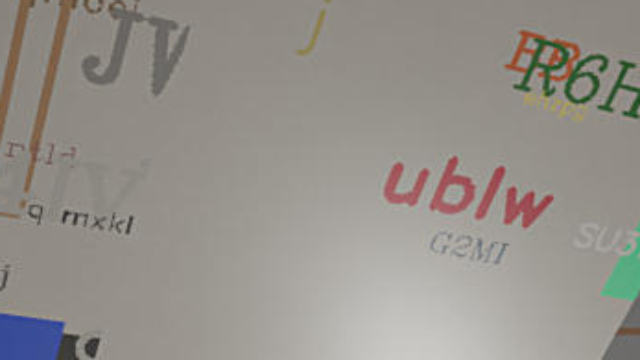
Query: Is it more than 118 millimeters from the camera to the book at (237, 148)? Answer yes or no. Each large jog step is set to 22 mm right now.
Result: yes
